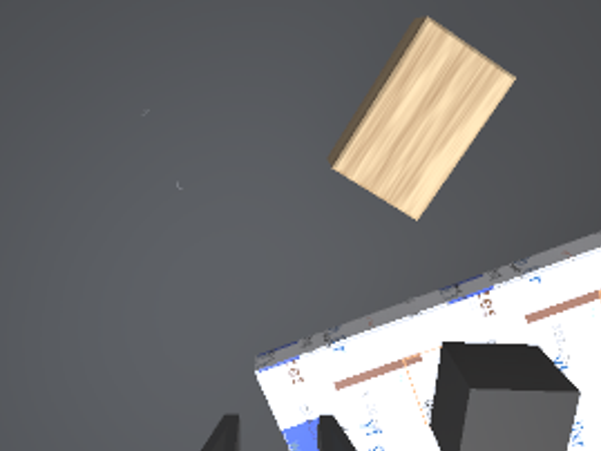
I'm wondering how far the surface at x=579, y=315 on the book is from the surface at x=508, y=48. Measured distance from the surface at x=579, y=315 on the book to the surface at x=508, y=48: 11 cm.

11 cm

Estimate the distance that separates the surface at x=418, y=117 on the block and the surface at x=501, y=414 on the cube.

roughly 11 cm

